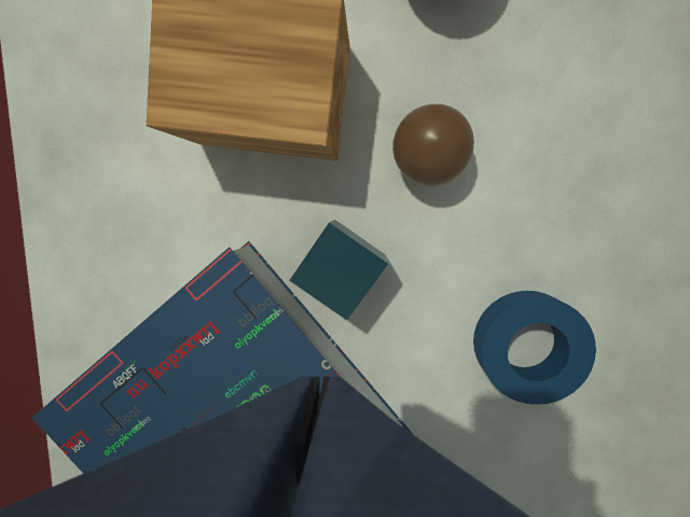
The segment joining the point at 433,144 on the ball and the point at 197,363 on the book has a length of 16cm.
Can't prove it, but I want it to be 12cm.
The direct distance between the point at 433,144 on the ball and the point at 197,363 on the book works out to 16cm.
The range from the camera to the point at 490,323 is 22cm.
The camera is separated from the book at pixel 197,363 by 21.5cm.
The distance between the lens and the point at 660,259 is 22.7cm.
